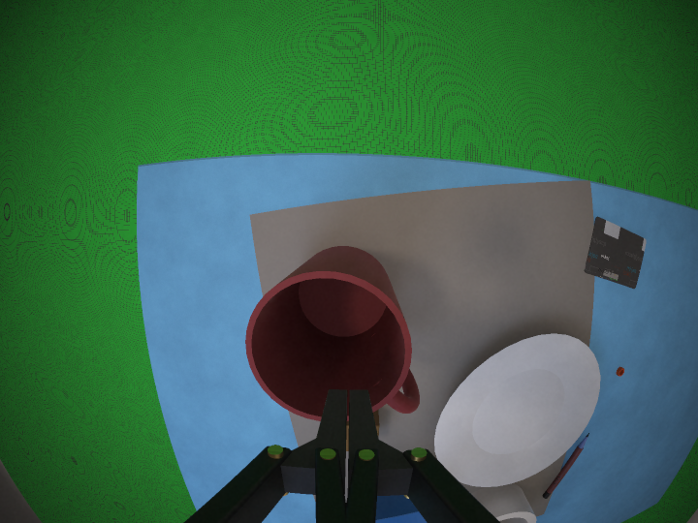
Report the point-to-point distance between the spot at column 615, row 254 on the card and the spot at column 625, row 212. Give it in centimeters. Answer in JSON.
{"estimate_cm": 4.5}
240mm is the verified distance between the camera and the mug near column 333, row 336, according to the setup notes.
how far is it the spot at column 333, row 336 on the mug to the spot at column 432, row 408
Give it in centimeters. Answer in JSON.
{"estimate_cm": 11.5}
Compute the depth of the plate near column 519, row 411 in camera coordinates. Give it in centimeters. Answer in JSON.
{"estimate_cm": 24.6}
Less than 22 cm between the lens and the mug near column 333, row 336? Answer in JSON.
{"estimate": false}
